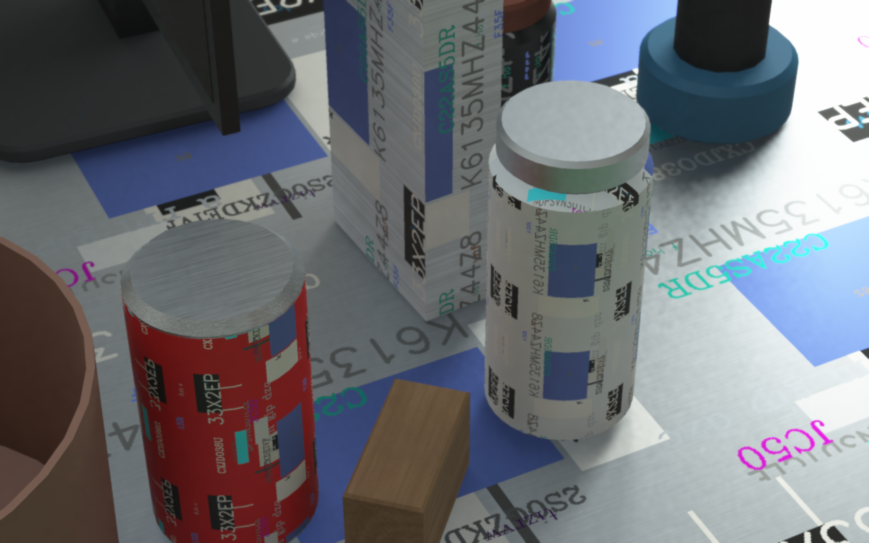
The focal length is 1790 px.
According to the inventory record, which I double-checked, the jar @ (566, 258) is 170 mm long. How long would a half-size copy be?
85 mm
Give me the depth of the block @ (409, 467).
772 mm
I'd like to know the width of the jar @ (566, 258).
70 mm
